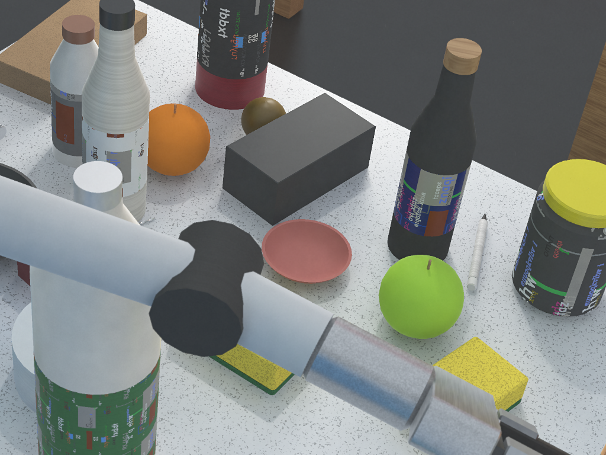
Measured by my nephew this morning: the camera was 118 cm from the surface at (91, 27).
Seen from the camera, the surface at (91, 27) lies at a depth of 118 cm.
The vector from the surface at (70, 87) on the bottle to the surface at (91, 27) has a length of 6 cm.
